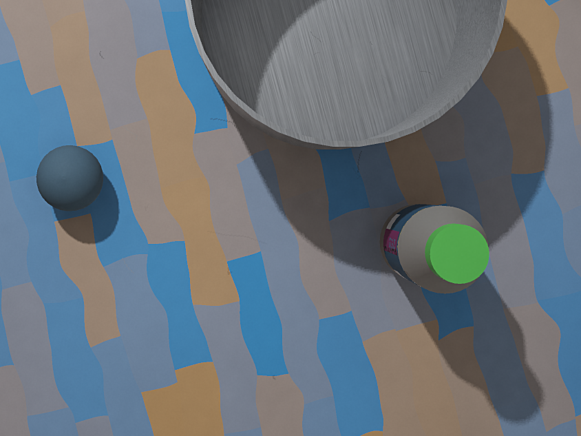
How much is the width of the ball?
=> Around 3.9 cm, I'd say.
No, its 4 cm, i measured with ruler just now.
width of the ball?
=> 4 cm
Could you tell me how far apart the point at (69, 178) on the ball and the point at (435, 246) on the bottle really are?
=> Straight line: 22.1 cm.
